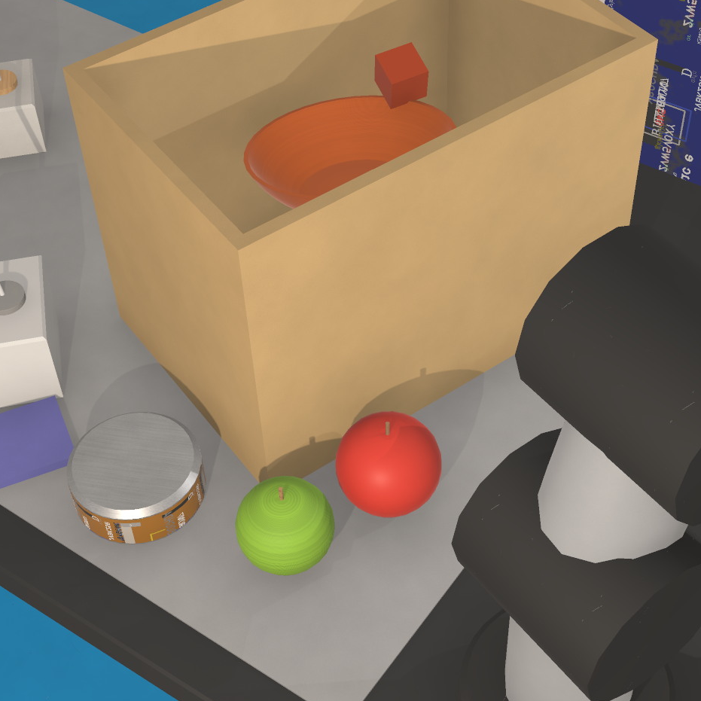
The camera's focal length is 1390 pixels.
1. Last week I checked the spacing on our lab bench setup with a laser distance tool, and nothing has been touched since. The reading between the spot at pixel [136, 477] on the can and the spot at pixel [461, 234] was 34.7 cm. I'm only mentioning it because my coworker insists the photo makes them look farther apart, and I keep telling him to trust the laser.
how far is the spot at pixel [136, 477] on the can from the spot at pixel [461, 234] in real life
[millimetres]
347 millimeters
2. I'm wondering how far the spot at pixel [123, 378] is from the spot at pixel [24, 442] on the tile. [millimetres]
~117 millimeters
